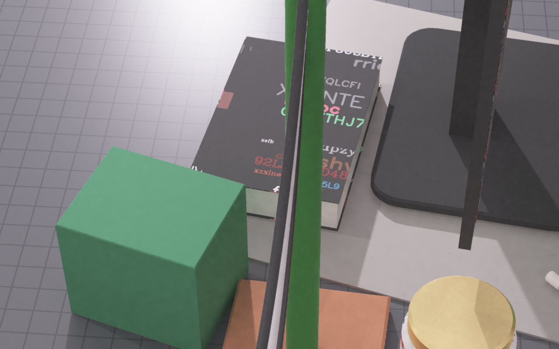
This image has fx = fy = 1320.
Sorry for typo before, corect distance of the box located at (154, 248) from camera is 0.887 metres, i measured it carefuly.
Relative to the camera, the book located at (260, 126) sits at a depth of 1.061 metres.
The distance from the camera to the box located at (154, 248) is 0.887 metres.
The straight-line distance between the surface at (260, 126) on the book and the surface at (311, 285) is 0.235 metres.
